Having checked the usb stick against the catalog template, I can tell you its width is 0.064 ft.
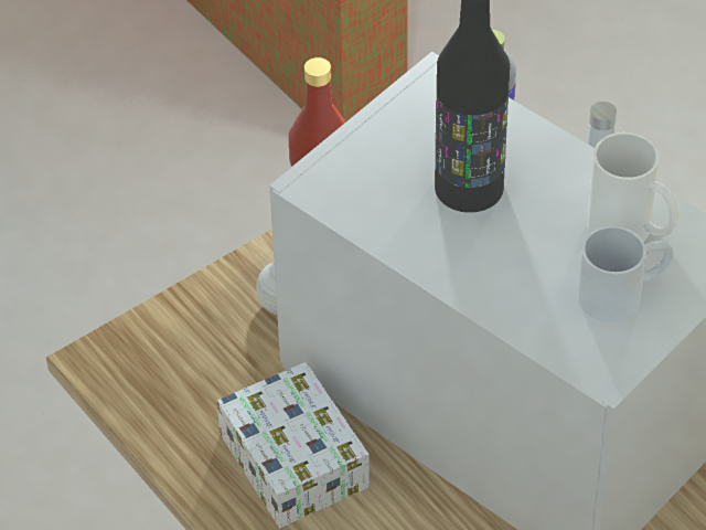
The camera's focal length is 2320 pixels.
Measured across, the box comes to 0.4 ft.
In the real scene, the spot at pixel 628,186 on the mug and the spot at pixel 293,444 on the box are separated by 1.6 ft, point to point.
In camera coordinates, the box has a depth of 8.6 ft.
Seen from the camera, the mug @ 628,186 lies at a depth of 7.9 ft.
